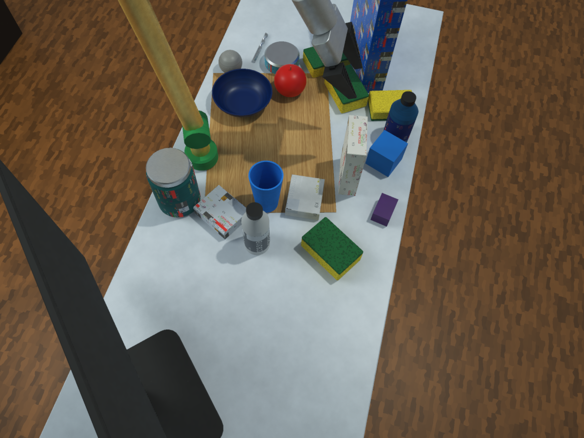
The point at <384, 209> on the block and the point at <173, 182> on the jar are 42 cm apart.
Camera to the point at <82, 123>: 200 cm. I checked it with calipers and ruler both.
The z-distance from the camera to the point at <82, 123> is 200 cm.
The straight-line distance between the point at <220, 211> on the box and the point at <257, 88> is 35 cm.
